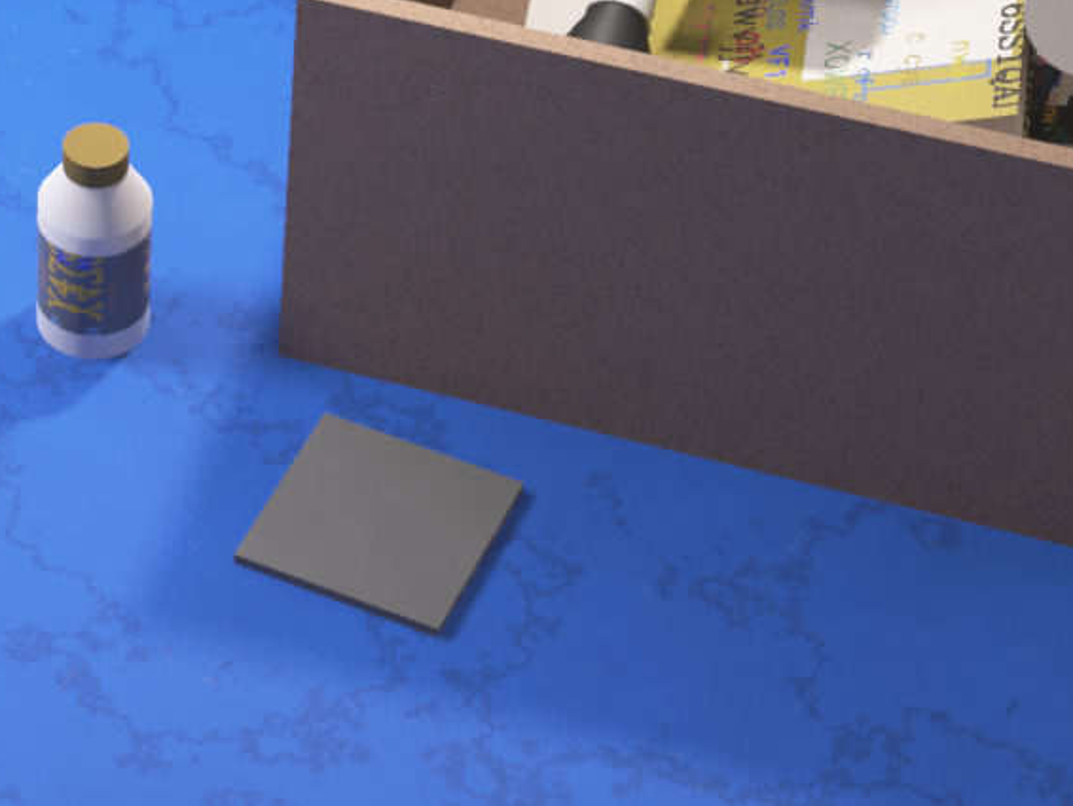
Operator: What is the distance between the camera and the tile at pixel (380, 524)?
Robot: 2.12 metres.
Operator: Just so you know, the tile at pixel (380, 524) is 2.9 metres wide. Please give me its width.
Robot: It looks closer to 0.1 metres, so I'd double-check that 2.9 metres.
